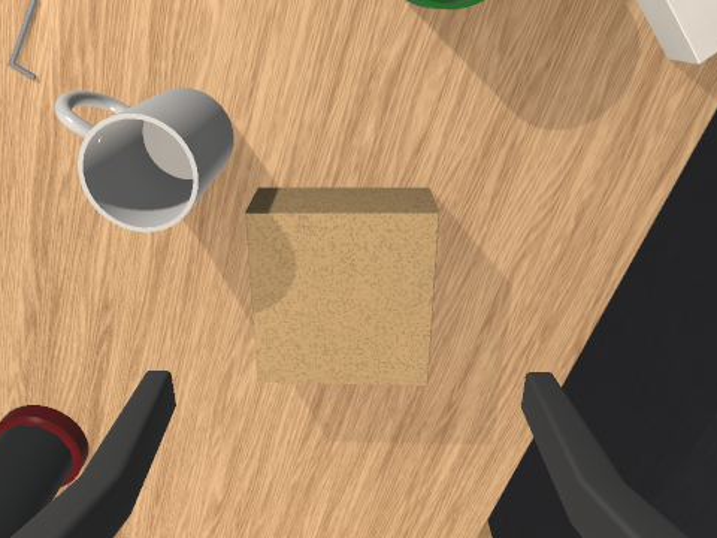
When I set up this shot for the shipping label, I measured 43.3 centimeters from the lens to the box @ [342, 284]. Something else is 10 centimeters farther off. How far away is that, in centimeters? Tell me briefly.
That comes to 53.3 centimeters.
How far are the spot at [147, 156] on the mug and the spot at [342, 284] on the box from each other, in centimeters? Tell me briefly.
17.9 centimeters
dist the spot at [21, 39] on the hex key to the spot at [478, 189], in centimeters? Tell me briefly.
35.5 centimeters
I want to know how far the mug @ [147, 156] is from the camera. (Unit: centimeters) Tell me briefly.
44.5 centimeters from the camera.
